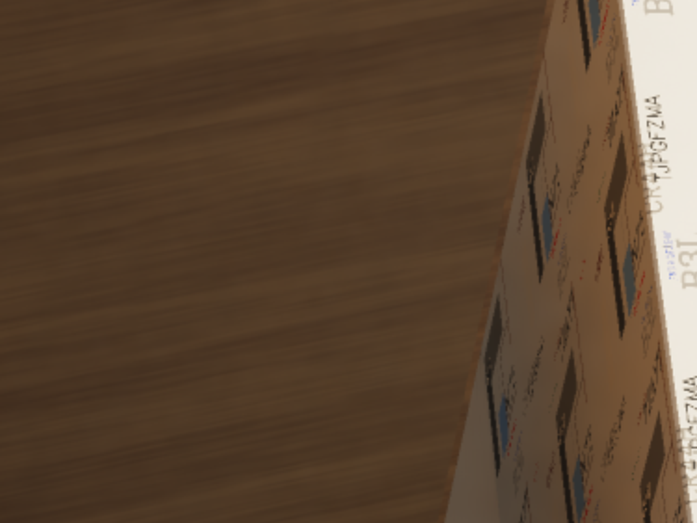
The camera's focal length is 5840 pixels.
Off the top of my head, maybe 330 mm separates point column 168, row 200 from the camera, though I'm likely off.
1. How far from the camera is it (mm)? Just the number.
978
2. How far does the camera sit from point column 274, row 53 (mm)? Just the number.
956
